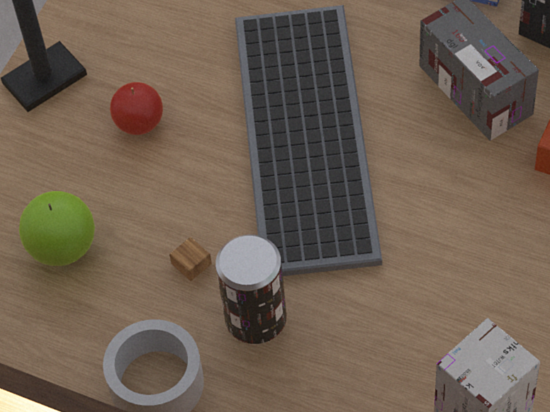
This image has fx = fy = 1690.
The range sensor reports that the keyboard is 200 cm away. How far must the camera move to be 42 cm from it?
158 cm
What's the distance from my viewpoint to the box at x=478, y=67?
roughly 194 cm
